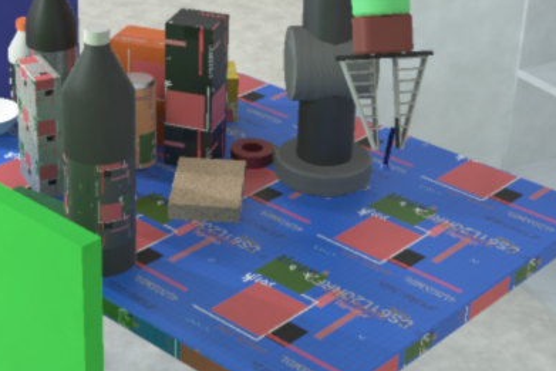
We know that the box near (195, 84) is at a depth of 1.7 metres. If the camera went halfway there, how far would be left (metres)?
It works out to 0.85 metres.
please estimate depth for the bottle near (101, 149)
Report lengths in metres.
That's 1.43 metres.
